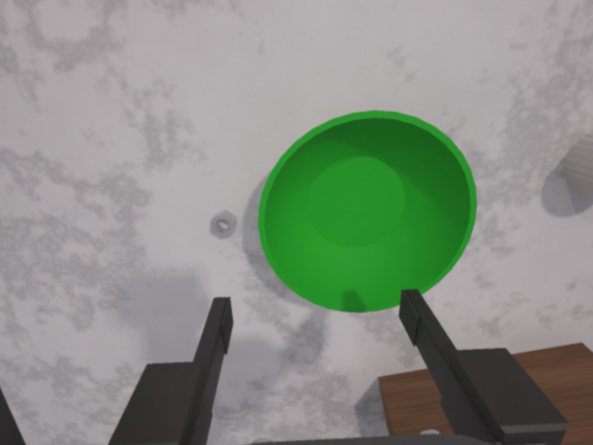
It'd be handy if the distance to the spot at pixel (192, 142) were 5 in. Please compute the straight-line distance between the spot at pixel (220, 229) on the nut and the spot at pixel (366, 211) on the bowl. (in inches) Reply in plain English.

Somewhere around 3.3 in.

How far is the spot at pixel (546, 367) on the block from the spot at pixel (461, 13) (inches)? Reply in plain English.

8.7 in

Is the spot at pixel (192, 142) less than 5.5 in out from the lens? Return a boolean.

False

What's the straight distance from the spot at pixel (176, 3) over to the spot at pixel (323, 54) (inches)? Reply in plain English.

Straight line: 2.8 in.

